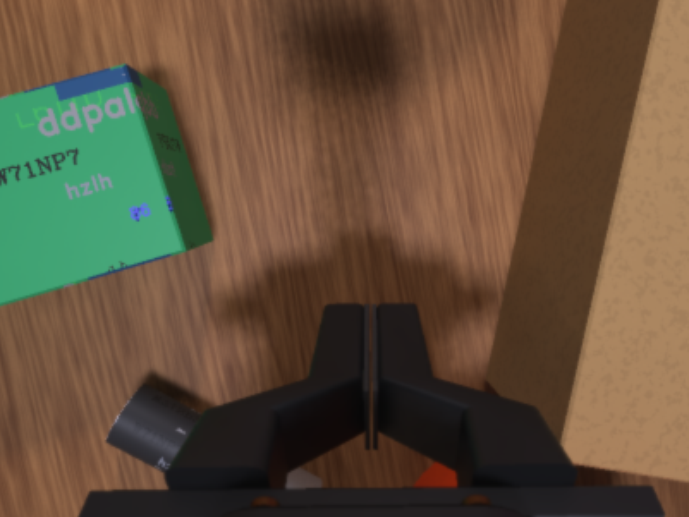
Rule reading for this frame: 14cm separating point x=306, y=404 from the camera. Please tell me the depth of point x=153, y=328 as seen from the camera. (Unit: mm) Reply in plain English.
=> That's 254 mm.
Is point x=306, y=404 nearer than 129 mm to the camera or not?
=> No
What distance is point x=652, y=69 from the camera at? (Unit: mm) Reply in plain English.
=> The depth is 165 mm.
